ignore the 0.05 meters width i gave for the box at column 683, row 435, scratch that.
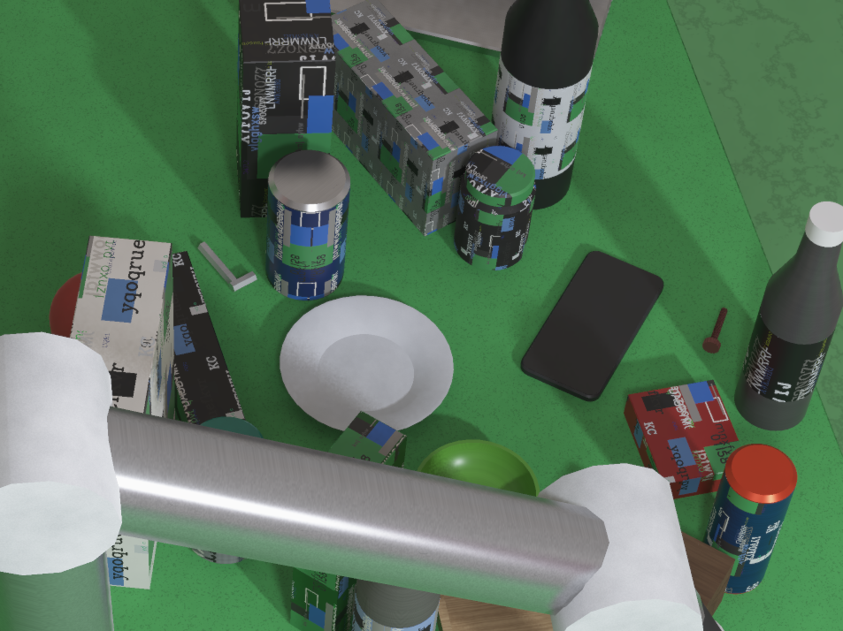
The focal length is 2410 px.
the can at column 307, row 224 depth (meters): 1.92
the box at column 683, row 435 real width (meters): 0.08
